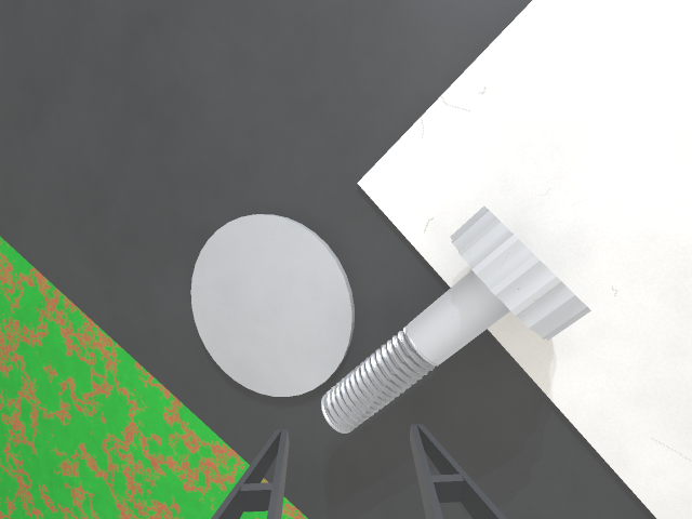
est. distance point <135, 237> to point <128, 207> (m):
0.019
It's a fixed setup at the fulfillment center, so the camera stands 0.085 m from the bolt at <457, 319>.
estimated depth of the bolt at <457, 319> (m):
0.085
